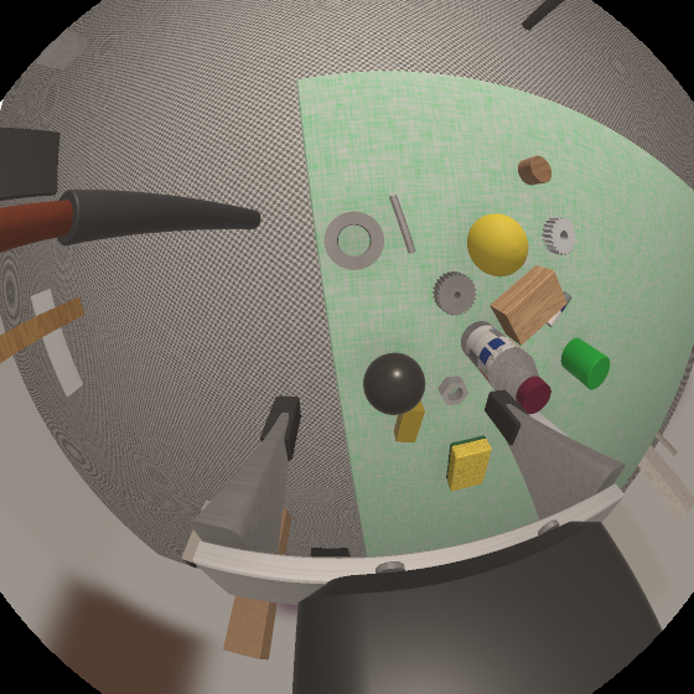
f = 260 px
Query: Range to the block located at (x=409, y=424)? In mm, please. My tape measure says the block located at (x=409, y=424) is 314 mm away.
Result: 314 mm
